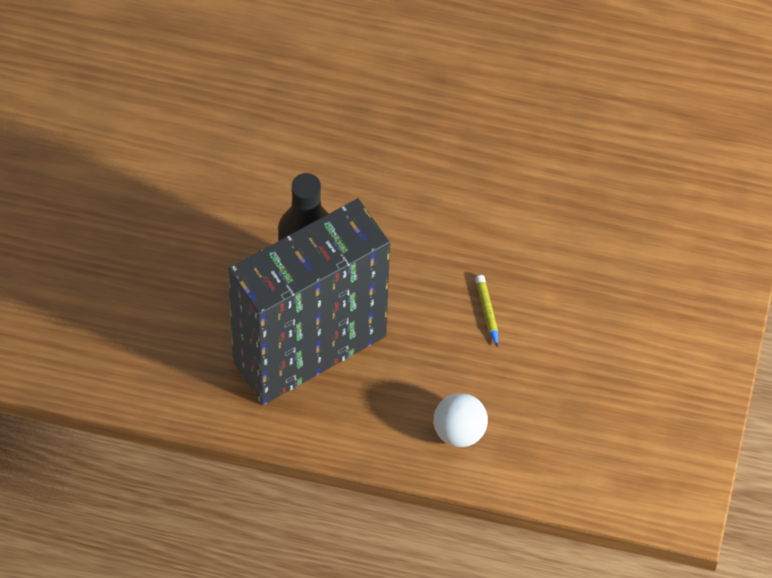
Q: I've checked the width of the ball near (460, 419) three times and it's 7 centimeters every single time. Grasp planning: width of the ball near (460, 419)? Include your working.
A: Physical size ≈ 7.0 cm (your figure)
There's nothing to calculate: the width is 7.0 cm.
